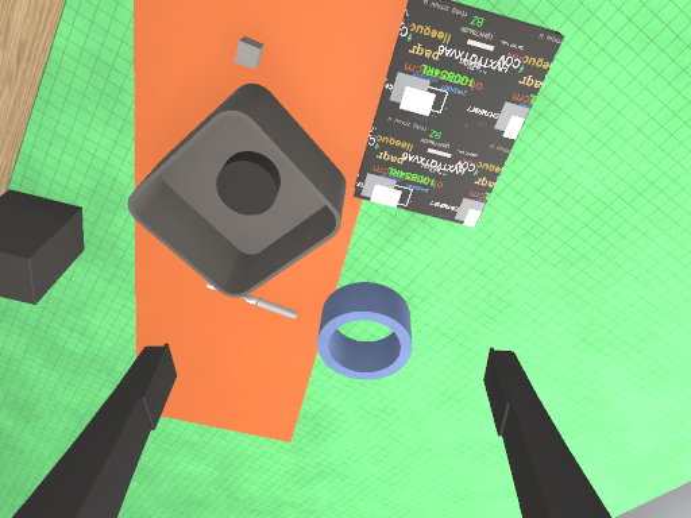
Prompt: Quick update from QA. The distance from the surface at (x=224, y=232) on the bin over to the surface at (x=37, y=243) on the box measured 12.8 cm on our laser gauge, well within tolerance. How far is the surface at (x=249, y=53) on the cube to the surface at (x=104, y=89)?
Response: I get 10.9 cm.

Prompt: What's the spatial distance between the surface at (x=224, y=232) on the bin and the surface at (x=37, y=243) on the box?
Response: I'll go with the given 12.8 cm.

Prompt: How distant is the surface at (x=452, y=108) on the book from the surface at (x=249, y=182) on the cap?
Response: It comes to 14.5 cm.

